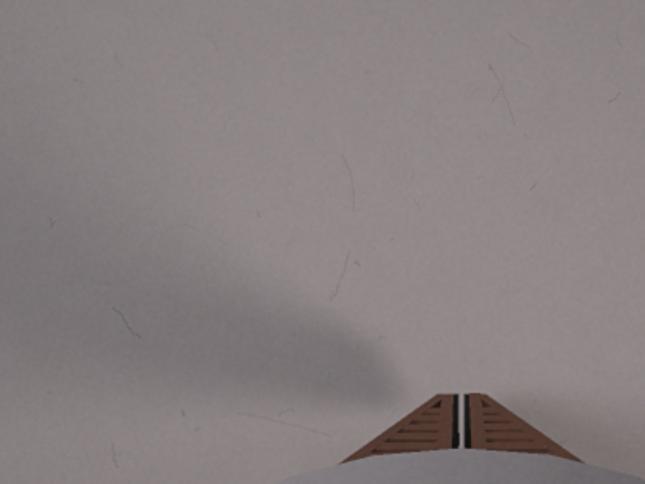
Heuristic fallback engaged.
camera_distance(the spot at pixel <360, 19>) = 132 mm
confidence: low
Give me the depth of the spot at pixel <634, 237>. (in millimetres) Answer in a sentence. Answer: I'd estimate 157 mm.
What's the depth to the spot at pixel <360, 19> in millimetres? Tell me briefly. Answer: 167 mm from the camera.
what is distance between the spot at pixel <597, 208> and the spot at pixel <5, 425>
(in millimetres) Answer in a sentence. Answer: I'd say 143 mm.
